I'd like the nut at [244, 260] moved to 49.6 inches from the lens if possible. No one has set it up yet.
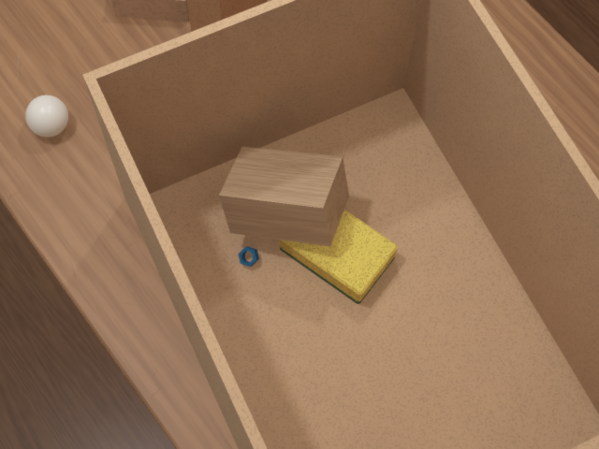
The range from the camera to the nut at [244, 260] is 36.4 inches.
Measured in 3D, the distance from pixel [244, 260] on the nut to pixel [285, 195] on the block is 3.6 inches.
